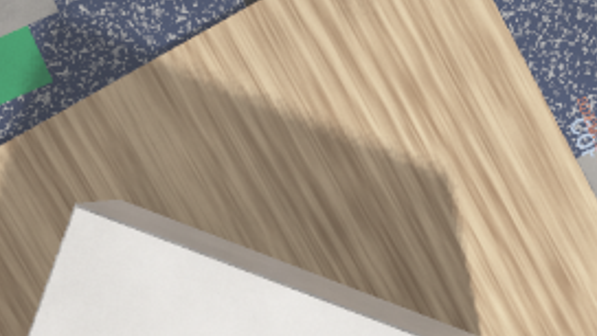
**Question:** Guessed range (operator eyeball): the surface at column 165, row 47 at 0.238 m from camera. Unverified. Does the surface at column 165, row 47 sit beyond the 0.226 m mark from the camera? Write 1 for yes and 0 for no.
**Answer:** 1

